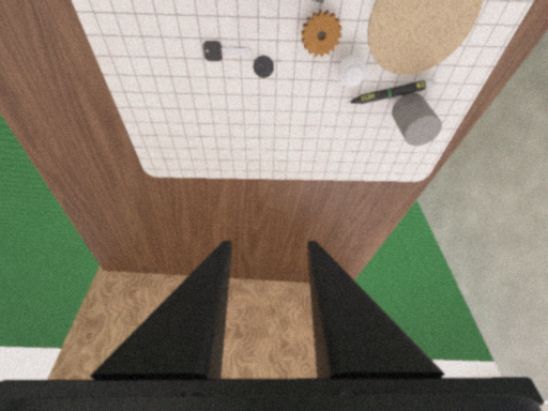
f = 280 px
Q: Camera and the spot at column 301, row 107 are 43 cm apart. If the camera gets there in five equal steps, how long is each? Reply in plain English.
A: That comes to 8.6 cm.
